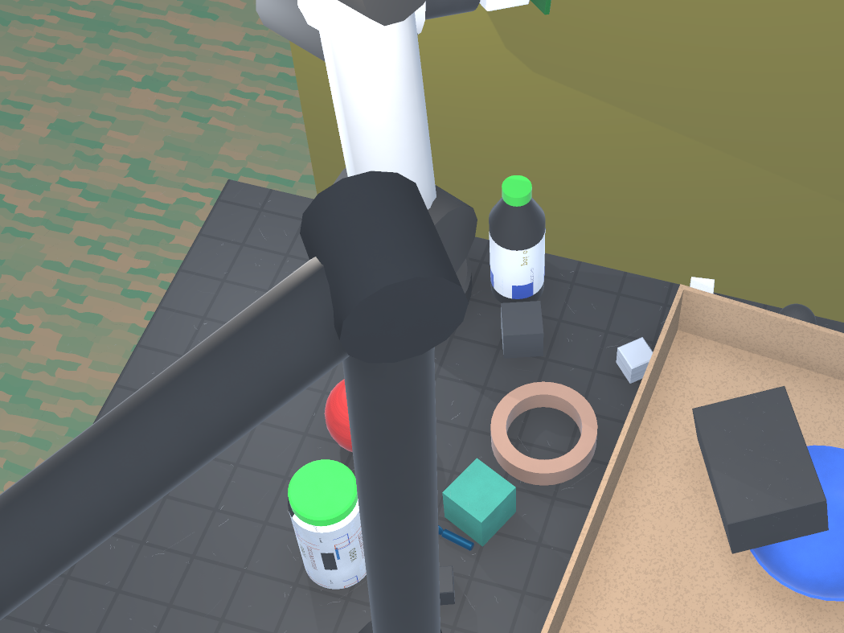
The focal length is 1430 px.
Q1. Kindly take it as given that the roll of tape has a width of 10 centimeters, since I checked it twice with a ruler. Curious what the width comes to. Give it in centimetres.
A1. 10 centimeters wide.

